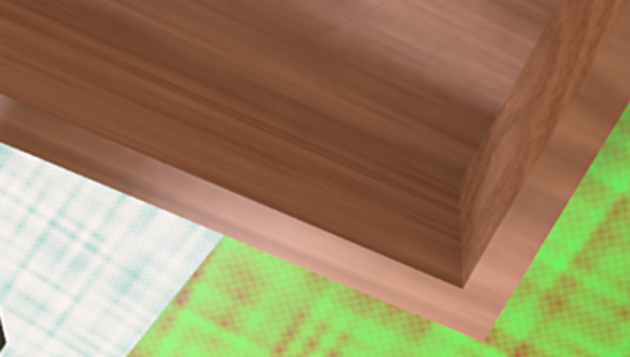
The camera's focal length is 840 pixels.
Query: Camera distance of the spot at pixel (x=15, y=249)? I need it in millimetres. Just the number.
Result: 163
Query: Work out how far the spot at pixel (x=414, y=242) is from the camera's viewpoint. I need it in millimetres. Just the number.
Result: 118
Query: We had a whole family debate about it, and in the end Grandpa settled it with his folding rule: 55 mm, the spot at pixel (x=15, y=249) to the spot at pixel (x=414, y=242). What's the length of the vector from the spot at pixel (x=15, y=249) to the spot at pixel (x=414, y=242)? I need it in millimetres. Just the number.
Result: 55
